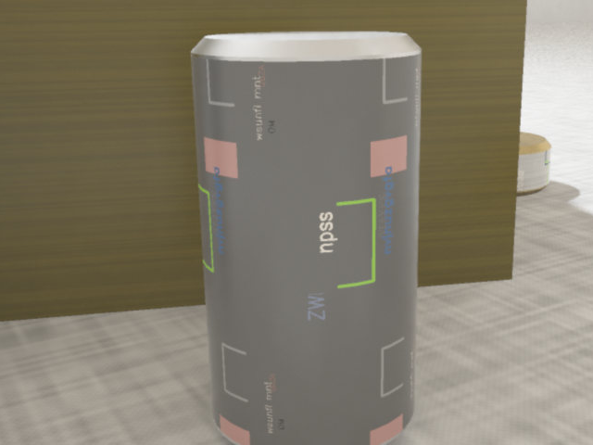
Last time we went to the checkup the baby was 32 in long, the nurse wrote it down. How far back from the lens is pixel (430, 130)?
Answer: About 13.8 in.
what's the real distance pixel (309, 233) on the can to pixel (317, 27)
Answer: About 5.9 in.
